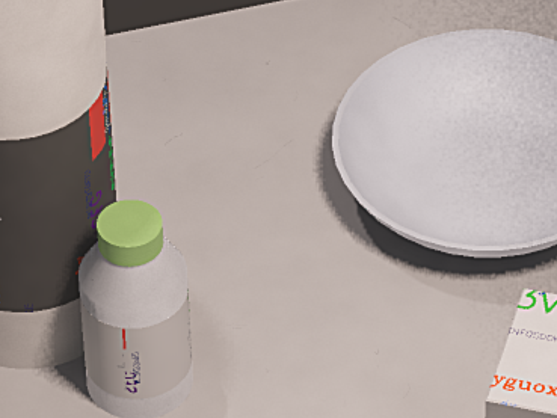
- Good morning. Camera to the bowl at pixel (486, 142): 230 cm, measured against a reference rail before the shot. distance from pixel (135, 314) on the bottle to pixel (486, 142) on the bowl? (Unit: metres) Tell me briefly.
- Straight line: 0.25 meters.
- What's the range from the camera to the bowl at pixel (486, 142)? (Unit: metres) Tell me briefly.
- 2.3 meters.
